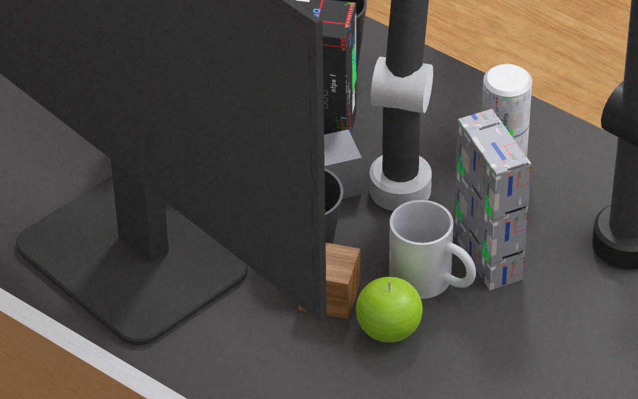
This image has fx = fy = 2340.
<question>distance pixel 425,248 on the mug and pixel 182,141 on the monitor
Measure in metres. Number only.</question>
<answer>0.3</answer>
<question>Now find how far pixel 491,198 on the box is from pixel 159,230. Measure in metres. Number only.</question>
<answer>0.36</answer>
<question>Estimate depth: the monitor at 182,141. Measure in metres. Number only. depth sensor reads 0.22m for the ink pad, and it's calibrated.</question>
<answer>2.3</answer>
